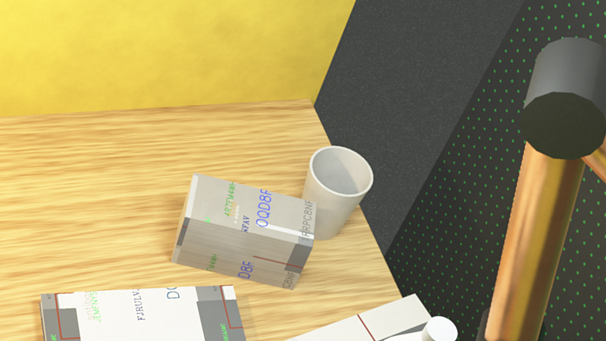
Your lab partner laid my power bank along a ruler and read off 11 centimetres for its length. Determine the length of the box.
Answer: close to 16 centimetres
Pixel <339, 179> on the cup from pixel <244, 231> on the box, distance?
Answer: Looks like 20 centimetres.
